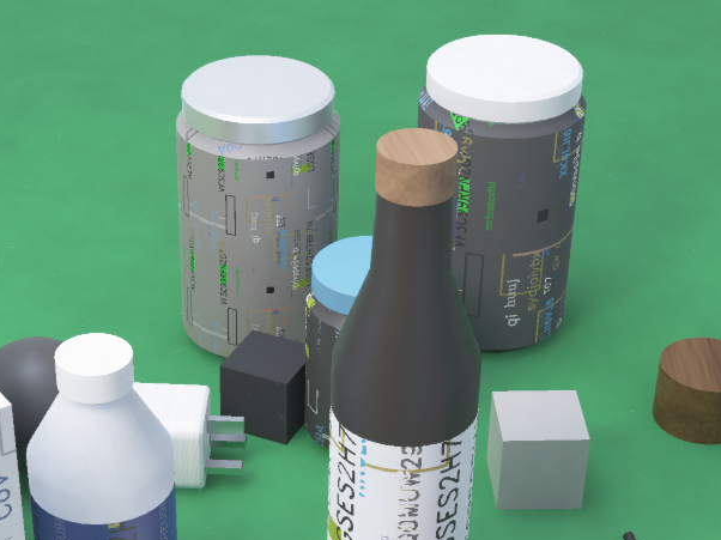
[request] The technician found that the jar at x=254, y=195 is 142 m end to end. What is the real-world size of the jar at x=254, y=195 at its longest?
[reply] 142 m can't be right. It looks like about 142 millimetres.
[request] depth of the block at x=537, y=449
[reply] 854 millimetres
